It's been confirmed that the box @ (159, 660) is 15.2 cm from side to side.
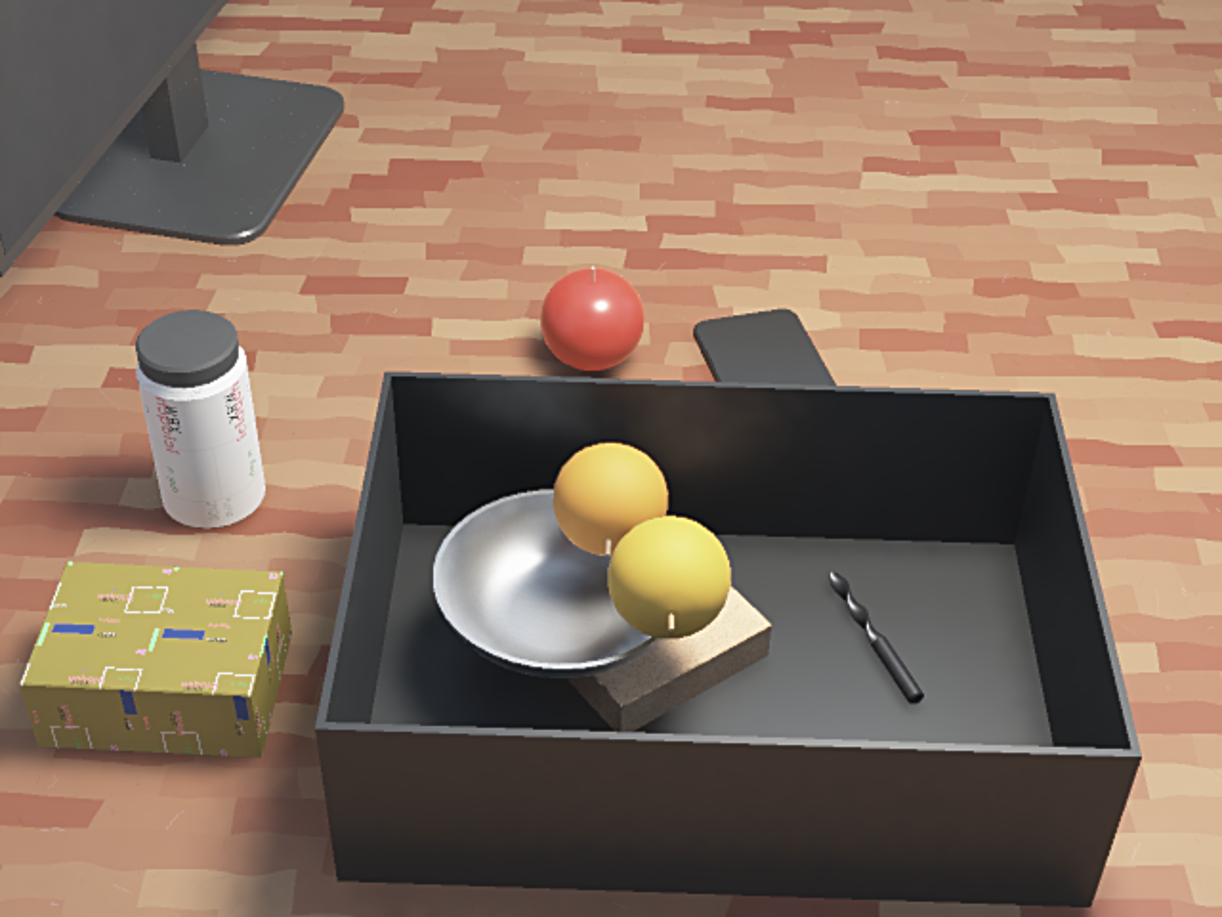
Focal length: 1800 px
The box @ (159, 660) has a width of 15.2 cm.
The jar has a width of 7.1 cm.
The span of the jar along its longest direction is 15.4 cm.
